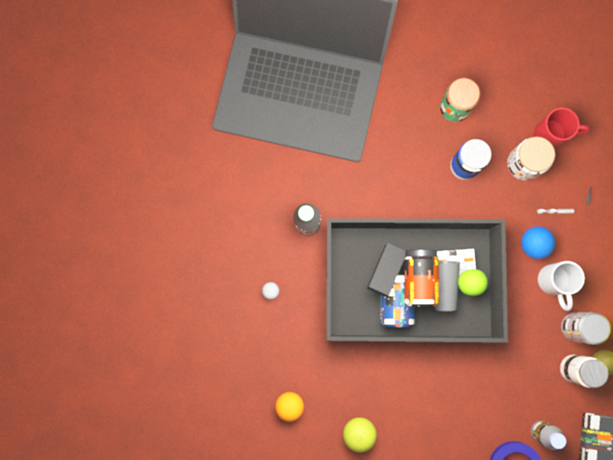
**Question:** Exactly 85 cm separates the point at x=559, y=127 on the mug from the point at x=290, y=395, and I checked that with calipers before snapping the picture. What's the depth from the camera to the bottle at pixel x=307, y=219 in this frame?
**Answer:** 146 cm

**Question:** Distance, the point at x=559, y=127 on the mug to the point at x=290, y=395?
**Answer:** 85 cm

